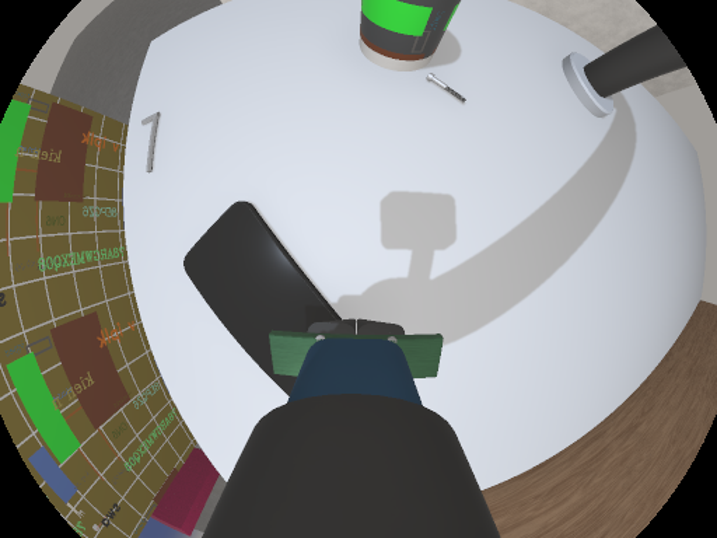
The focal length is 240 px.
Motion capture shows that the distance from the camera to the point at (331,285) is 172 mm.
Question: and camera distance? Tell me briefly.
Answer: The point at (331,285) sits 172 mm from the camera.

